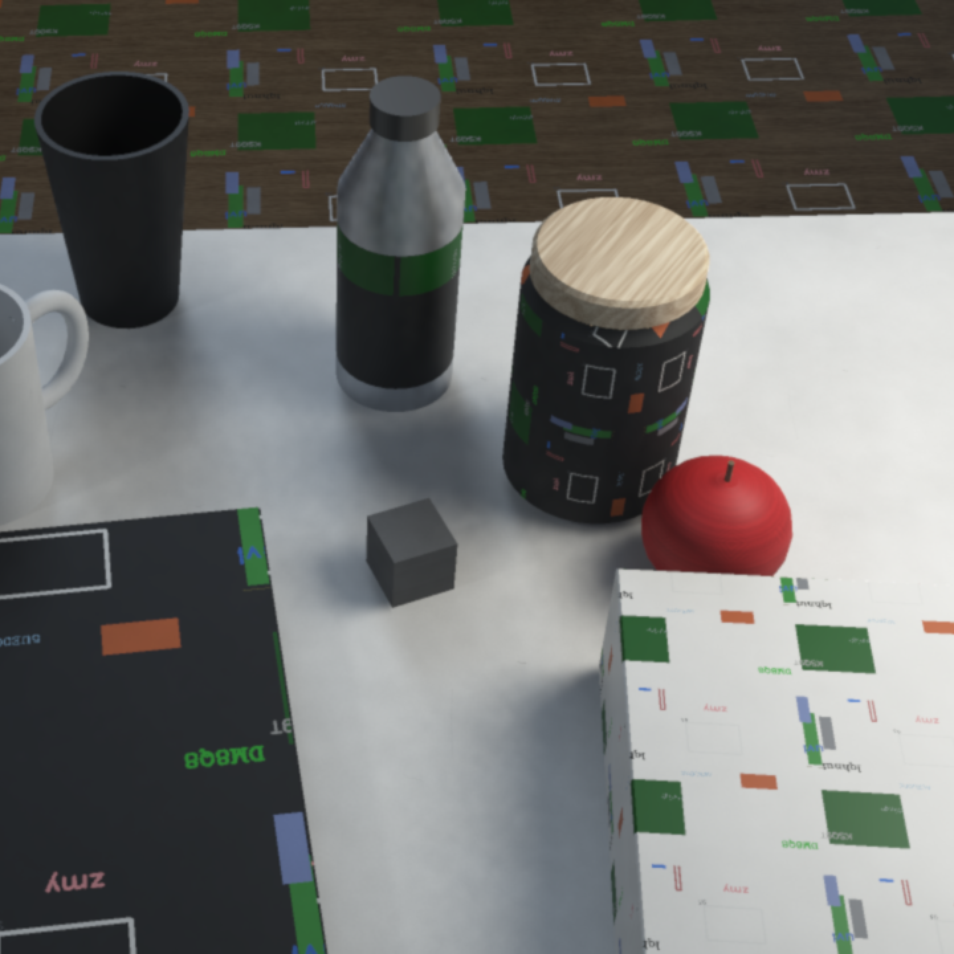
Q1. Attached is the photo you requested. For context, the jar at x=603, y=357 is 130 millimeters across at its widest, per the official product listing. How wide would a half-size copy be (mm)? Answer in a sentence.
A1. Going by the figure you gave, it's 65 millimeters.

